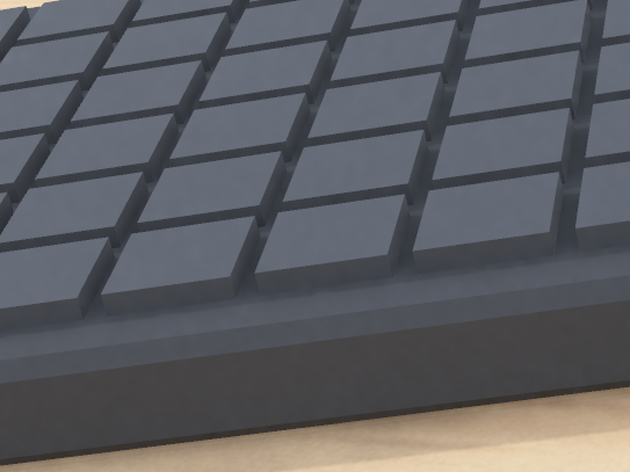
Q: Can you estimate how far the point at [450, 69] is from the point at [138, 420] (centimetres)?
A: Roughly 7.8 cm.
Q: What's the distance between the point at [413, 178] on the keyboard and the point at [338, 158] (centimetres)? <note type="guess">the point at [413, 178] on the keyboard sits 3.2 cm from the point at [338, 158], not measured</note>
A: approx 1.3 cm
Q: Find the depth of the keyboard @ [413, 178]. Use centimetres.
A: Maybe 30.1 cm.
